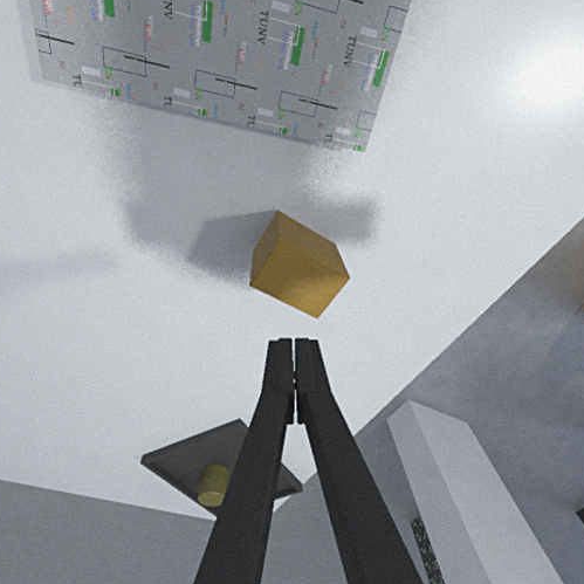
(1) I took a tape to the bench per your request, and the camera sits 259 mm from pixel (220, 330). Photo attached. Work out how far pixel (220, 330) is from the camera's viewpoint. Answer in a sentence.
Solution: The depth of pixel (220, 330) is 259 mm.
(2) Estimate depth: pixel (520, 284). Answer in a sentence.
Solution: The range from the camera to pixel (520, 284) is 887 mm.
